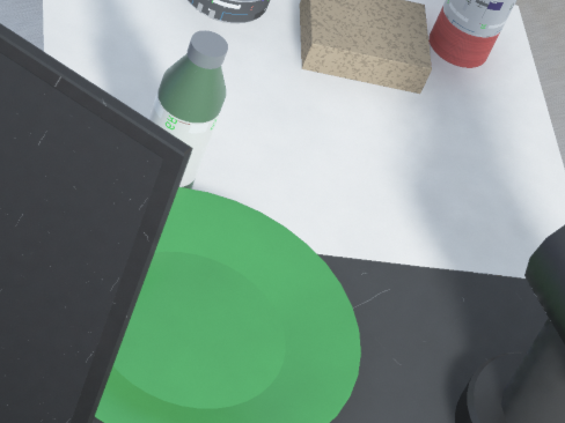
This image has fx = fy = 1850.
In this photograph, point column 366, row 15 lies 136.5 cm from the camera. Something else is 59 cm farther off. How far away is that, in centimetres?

195.5 cm

